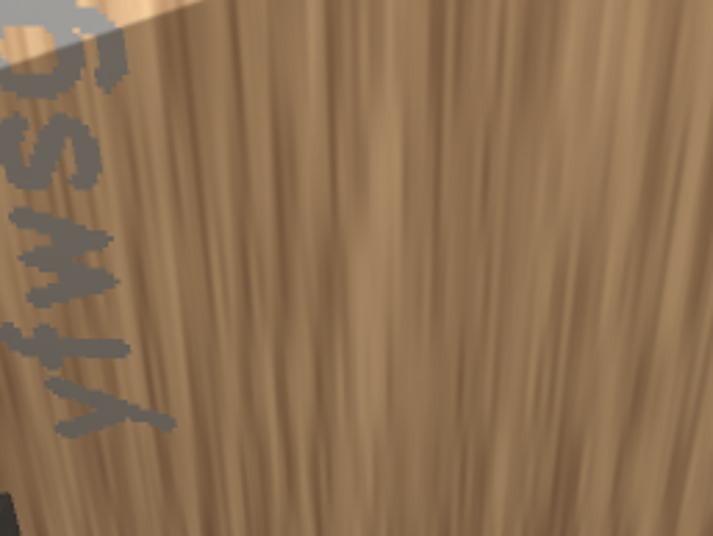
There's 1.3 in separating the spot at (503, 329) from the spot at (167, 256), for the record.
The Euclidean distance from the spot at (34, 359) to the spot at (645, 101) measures 2.5 in.
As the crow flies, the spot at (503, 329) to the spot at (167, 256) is 1.3 in.
